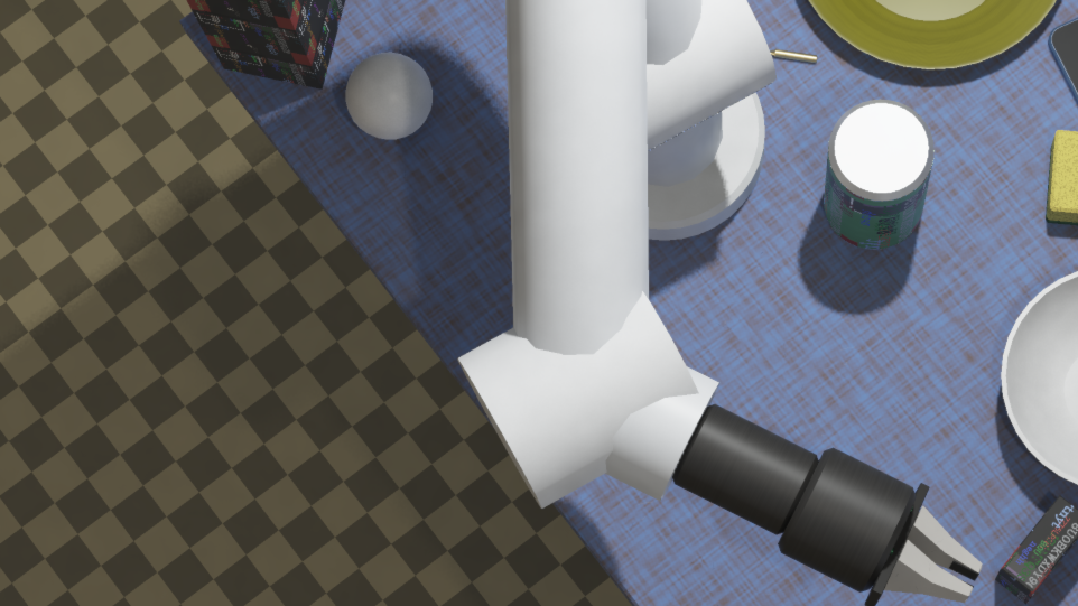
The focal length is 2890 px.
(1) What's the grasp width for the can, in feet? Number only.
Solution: 0.2
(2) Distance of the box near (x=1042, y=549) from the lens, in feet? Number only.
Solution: 6
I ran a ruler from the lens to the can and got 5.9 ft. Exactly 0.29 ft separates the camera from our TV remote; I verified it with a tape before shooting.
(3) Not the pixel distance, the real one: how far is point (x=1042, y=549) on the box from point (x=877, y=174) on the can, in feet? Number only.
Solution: 0.8
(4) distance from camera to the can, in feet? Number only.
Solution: 5.9
